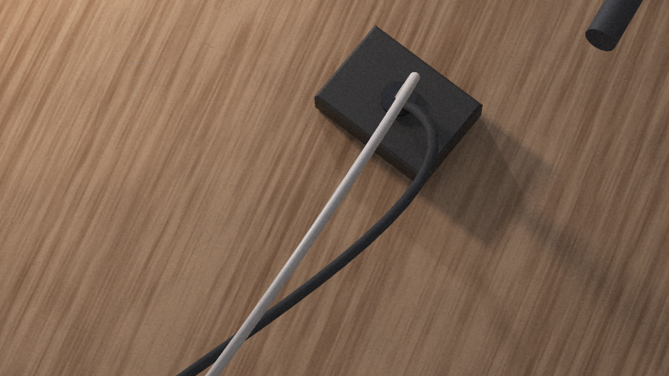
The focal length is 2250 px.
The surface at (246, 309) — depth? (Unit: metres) 1.56 m.
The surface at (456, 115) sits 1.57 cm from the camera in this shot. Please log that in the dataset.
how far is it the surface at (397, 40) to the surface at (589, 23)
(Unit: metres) 0.14 m.
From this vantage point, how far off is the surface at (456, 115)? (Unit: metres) I think there's been a mix-up: it looks like 1.57 m, not 1.57 cm.
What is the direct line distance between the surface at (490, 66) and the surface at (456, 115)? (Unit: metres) 0.06 m.
